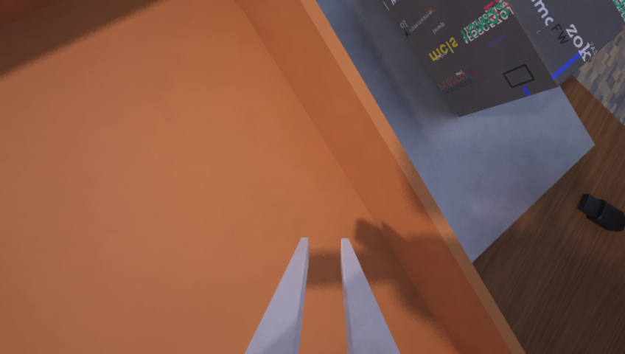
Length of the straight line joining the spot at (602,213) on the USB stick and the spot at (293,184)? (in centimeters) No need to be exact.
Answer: approx. 21 cm
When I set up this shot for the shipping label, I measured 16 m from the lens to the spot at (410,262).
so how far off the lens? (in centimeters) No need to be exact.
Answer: Roughly 16 cm. The 16 m figure must have the wrong number or unit.
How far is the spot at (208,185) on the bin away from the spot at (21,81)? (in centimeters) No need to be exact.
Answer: approx. 10 cm
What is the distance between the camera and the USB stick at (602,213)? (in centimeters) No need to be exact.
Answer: approx. 21 cm
